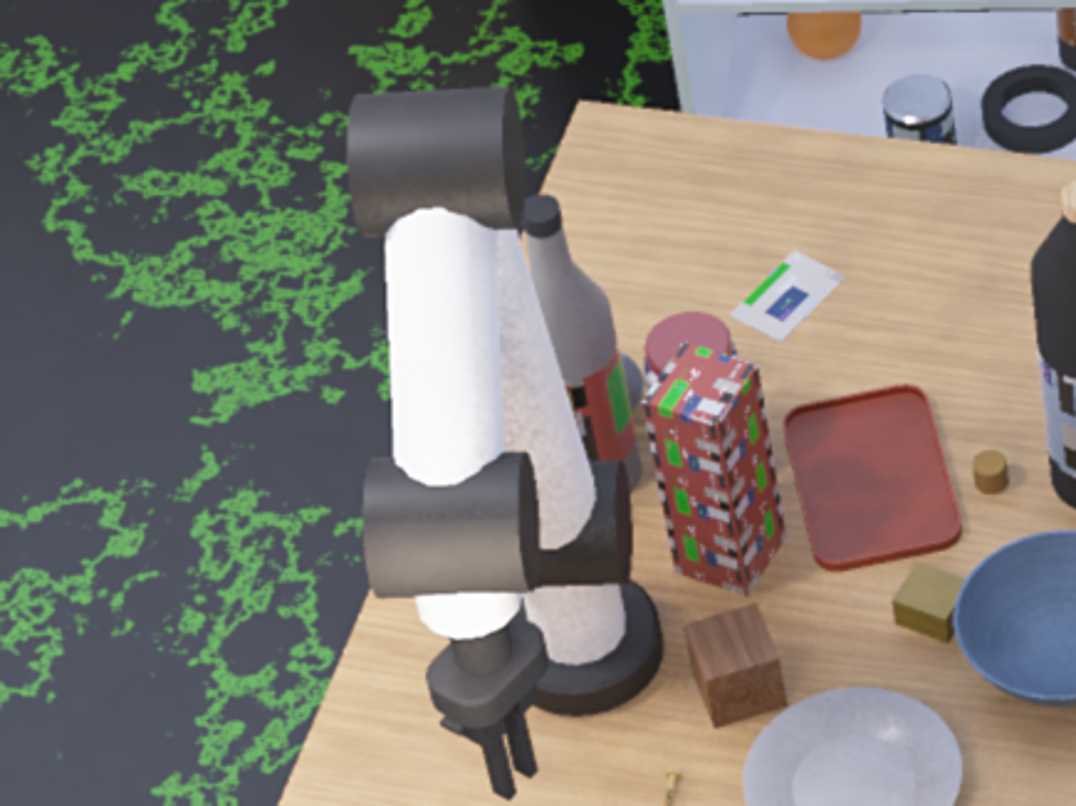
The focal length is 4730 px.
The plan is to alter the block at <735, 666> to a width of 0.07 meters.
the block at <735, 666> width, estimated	0.06 meters
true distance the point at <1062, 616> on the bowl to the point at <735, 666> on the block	0.26 meters
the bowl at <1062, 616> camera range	3.58 meters
